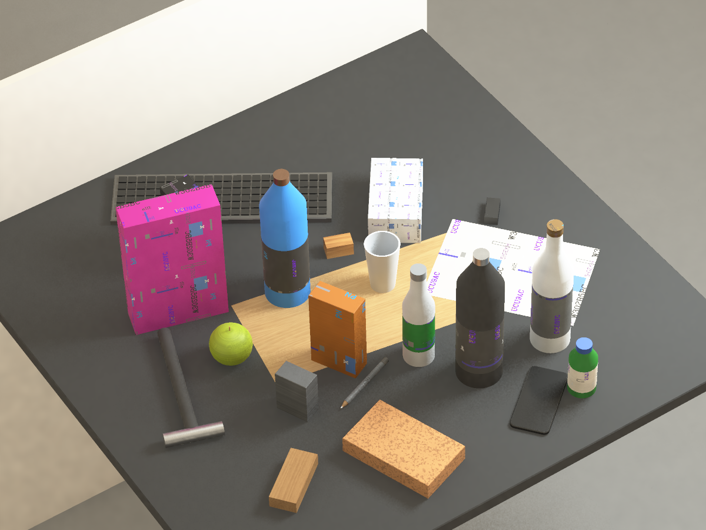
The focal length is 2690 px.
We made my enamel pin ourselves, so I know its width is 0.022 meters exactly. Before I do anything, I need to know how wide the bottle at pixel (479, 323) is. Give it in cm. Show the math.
Distance from the camera ≈ 486.8 cm
Edges: (456, 317), (504, 318)
Size in the image = √((504 - 456)² + (318 - 317)²) = 48 px
True size = distance from the camera · size in the image / focal length = 486.8 · 48 / 2690 = 8.7 cm
